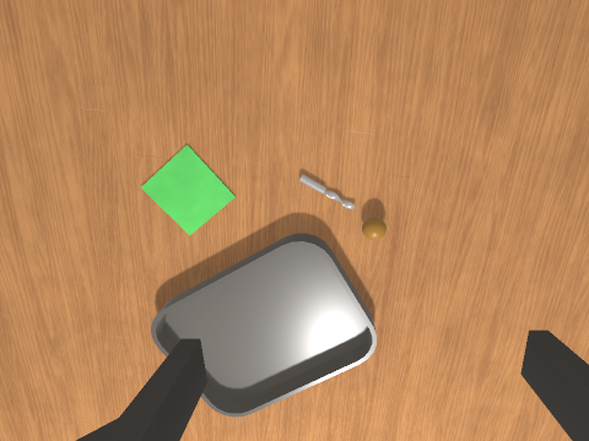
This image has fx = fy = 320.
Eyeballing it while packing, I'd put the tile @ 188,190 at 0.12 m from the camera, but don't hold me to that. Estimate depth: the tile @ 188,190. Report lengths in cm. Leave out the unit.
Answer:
40.2
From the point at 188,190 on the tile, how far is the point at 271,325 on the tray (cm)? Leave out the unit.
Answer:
21.1
